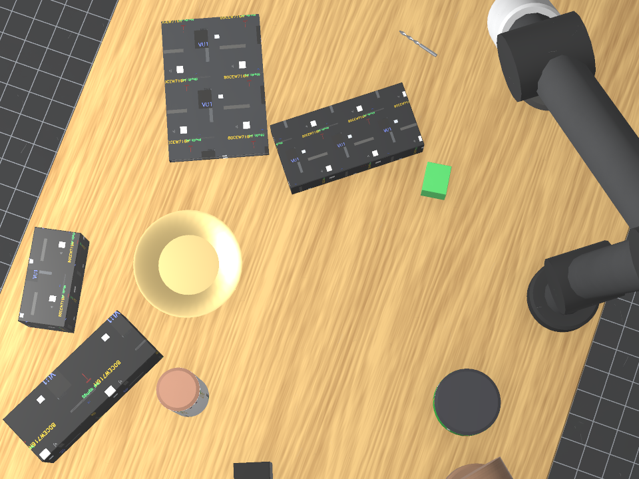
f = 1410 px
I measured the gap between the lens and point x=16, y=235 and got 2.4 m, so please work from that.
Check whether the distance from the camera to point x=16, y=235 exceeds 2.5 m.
No
